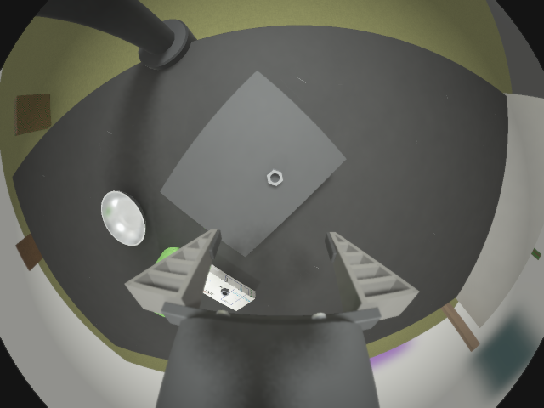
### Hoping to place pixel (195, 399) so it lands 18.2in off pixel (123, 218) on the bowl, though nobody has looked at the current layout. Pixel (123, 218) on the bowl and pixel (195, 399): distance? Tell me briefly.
About 15.2in, straight-line.

